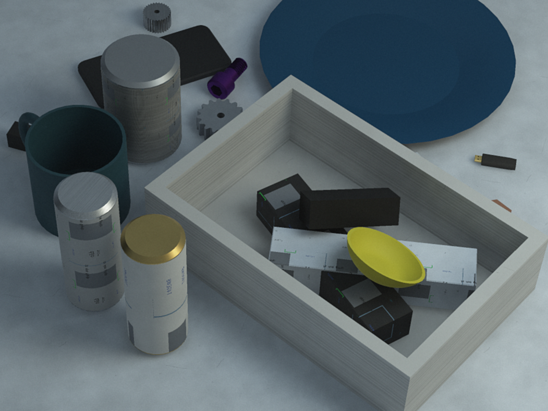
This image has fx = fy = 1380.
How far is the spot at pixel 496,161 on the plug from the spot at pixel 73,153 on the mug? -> about 41 centimetres
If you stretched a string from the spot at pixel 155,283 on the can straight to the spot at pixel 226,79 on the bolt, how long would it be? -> about 34 centimetres
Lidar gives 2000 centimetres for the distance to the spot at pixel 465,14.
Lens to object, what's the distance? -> About 150 centimetres, going by the photo. Is 2000 centimetres a typo?
